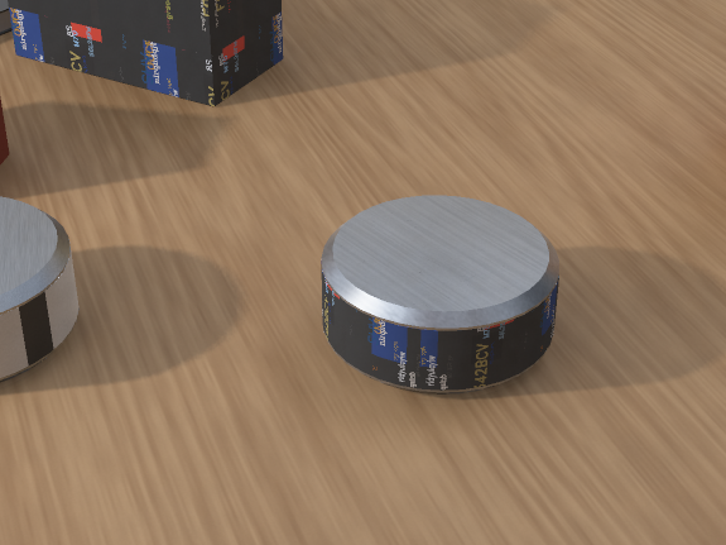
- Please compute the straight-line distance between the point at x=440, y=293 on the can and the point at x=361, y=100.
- Measured in 3D, the distance from the point at x=440, y=293 on the can to the point at x=361, y=100 is 22 cm.
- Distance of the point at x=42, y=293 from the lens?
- The depth of the point at x=42, y=293 is 46 cm.
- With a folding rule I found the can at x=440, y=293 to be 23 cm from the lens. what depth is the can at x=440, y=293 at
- The z-distance from the camera to the can at x=440, y=293 is 23 cm.
